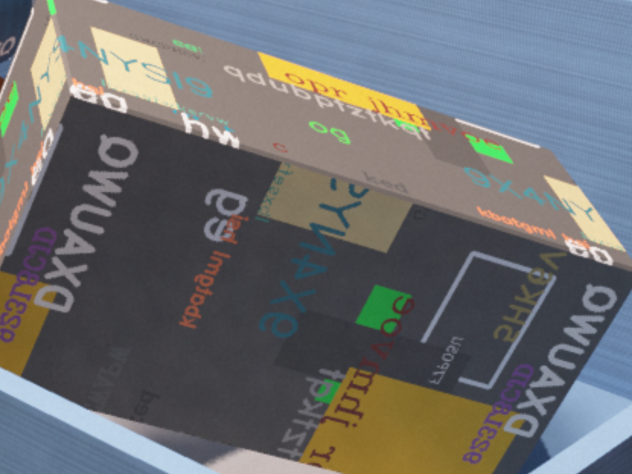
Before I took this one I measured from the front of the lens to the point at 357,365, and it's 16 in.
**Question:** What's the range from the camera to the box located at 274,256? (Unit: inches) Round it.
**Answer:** Roughly 15 in.

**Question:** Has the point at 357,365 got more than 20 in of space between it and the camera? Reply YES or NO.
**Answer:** NO.

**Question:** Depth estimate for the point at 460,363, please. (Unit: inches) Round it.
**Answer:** Roughly 16 in.

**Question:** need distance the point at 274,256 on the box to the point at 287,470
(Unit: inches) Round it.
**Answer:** Roughly 4 in.

